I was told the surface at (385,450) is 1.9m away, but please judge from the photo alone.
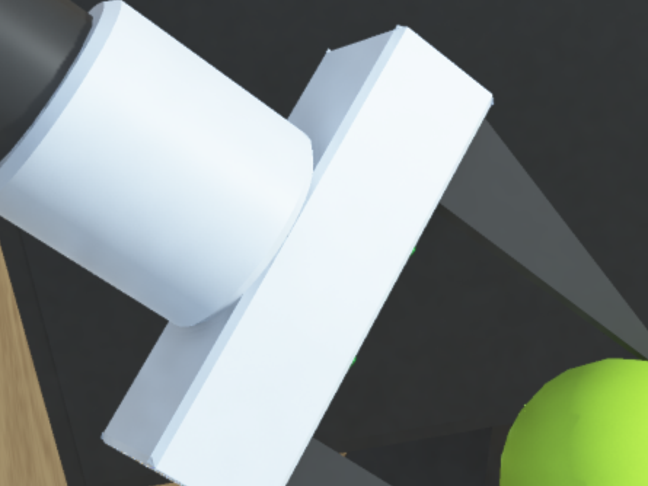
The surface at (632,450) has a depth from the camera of 0.345m.
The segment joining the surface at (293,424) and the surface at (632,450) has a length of 0.101m.
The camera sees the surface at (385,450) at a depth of 0.767m.
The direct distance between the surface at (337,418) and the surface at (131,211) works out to 0.331m.
